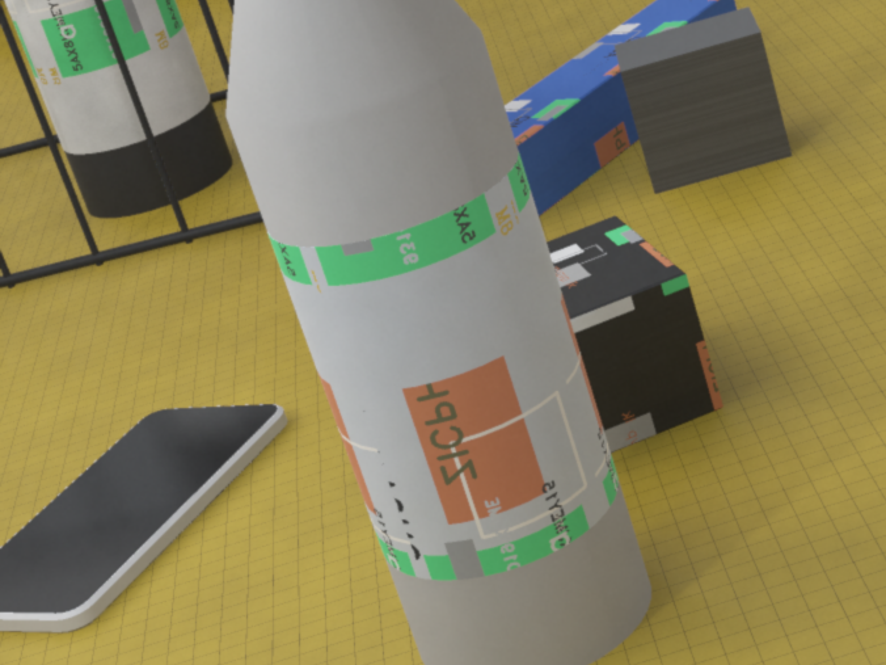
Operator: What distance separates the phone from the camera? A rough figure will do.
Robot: Around 0.8 metres.
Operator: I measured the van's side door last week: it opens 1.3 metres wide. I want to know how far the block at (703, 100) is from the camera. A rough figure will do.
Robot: It's 0.96 metres away.
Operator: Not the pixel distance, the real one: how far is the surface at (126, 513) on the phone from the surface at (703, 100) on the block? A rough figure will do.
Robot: About 0.33 metres apart.
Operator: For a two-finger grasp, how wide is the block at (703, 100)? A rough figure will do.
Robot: Around 0.06 metres across.
